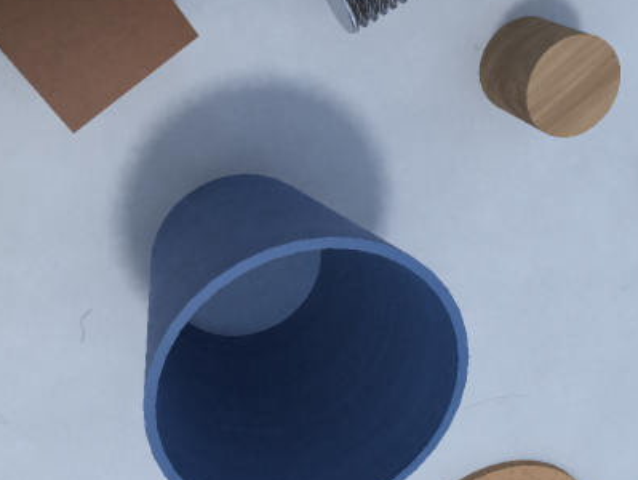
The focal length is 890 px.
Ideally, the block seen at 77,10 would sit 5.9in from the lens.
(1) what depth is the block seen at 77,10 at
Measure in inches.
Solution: 8.6
